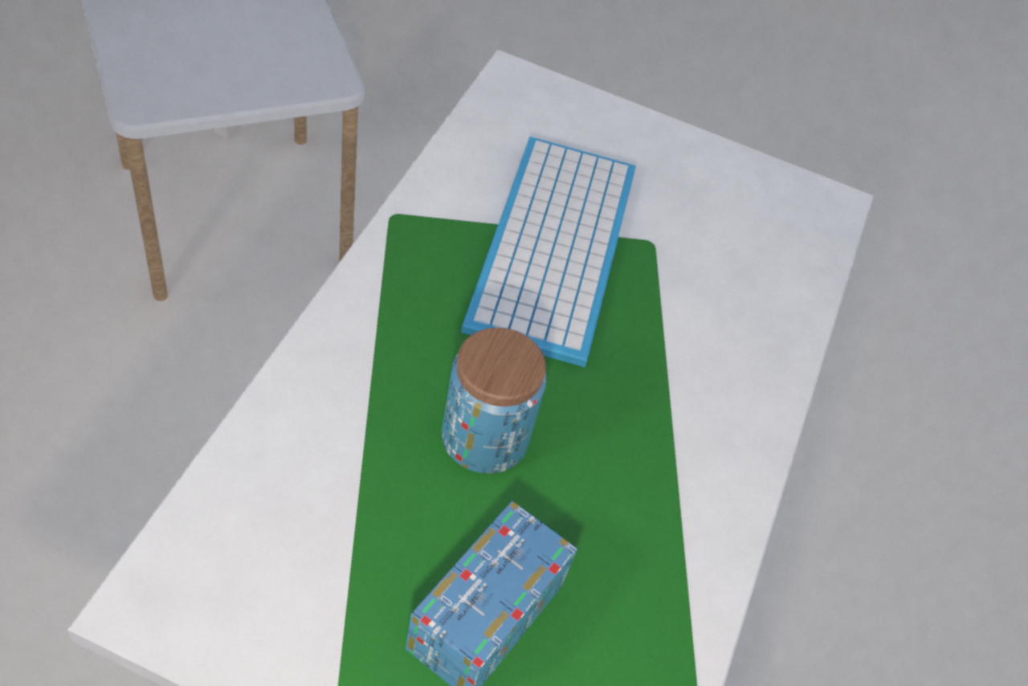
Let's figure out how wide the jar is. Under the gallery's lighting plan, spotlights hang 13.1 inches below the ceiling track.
Somewhere near 3.1 inches.
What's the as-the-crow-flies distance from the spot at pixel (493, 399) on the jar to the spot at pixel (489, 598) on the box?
~6.5 inches
